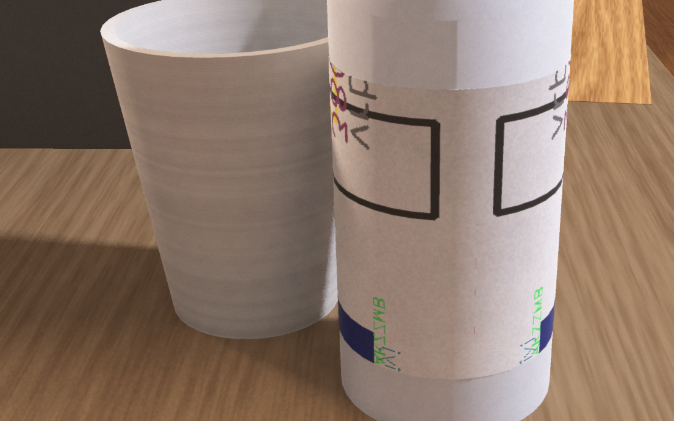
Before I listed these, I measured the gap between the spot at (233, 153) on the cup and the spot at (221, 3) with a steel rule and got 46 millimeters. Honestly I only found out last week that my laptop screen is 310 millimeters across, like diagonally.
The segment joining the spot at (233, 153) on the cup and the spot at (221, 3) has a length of 46 millimeters.
